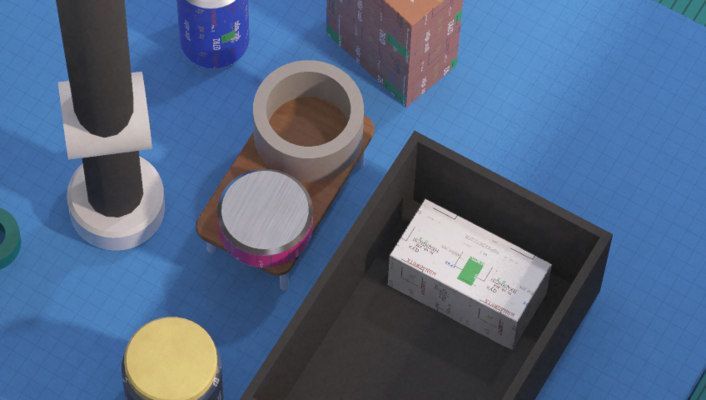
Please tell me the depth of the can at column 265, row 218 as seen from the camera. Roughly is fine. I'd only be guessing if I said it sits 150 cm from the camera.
~255 cm

